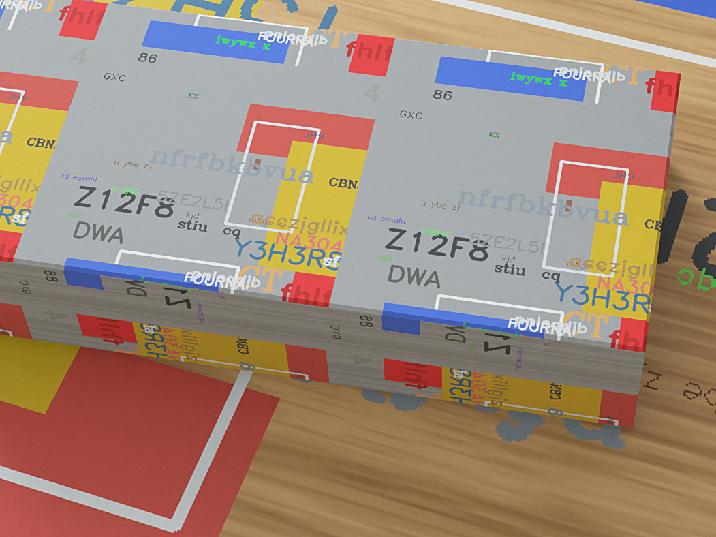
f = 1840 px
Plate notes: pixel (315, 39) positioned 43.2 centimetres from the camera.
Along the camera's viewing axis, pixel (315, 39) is 43.2 centimetres out.
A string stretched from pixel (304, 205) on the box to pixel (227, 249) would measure 2 centimetres.
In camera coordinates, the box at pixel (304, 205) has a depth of 40.4 centimetres.
